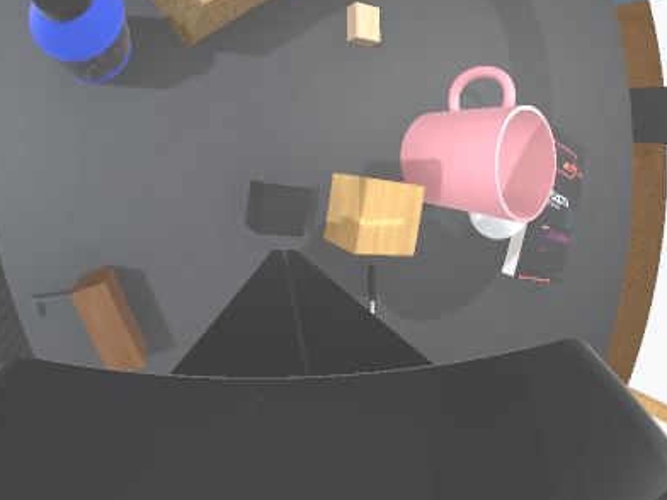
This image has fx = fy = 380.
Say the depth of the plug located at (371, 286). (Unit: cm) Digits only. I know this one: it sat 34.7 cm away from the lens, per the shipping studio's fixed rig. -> 34.7
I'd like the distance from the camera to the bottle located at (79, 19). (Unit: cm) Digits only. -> 12.1
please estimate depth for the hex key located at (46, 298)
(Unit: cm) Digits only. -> 22.3
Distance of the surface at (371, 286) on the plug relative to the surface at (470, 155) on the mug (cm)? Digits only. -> 14.7
